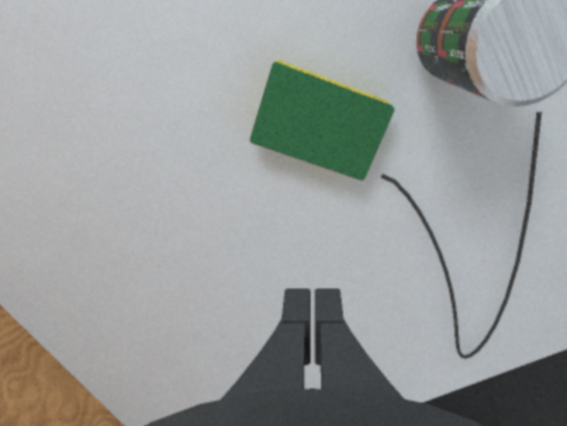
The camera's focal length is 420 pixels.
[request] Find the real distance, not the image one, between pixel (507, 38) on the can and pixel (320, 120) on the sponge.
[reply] 14.6 centimetres
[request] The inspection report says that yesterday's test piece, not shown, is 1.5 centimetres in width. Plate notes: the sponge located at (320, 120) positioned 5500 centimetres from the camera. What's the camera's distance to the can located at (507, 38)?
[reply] 21.1 centimetres
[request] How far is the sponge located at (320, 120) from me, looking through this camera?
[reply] Roughly 32.7 centimetres. The 5500 centimetres figure must have the wrong number or unit.
